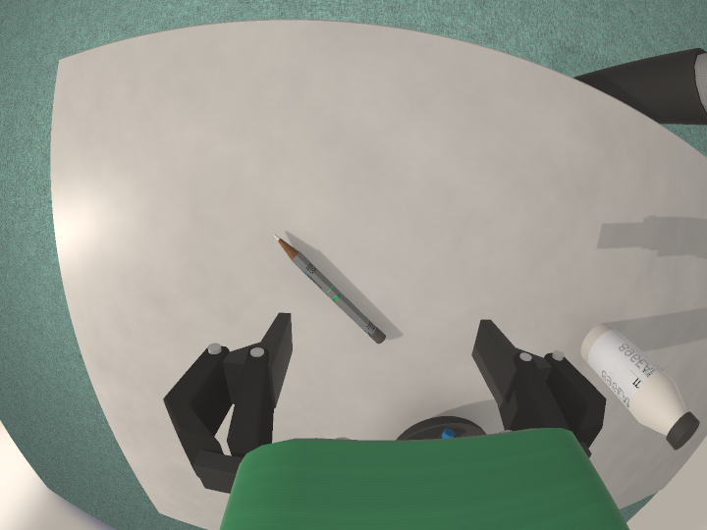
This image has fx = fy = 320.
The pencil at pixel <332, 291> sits 24.3 cm from the camera.
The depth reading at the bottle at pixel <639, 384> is 17.9 cm.
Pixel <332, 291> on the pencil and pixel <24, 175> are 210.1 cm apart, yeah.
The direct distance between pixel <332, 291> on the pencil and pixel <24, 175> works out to 210.1 cm.
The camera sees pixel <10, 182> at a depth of 108.9 cm.
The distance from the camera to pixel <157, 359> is 29.3 cm.
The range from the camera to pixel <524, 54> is 92.2 cm.
